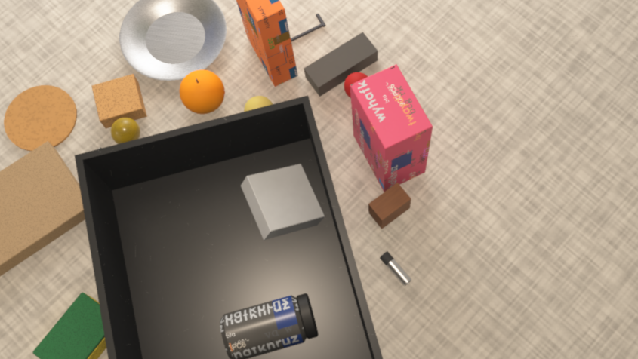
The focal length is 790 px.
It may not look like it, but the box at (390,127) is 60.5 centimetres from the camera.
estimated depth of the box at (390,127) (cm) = 60.5
